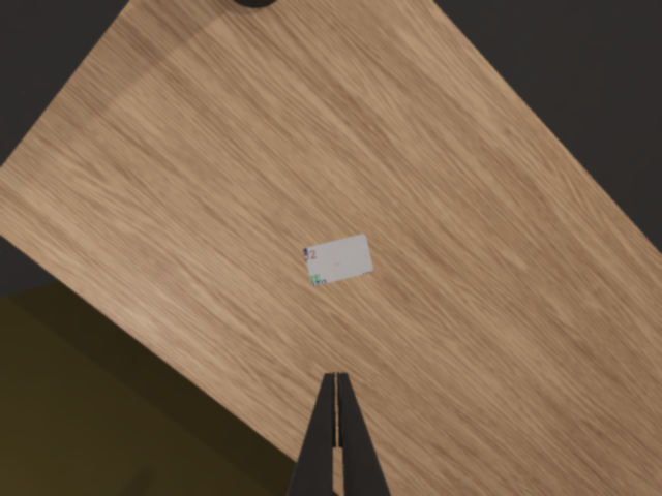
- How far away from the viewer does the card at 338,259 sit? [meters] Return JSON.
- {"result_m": 0.394}
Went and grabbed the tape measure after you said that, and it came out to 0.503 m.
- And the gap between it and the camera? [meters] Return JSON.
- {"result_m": 0.503}
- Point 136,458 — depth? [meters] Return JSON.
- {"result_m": 0.66}
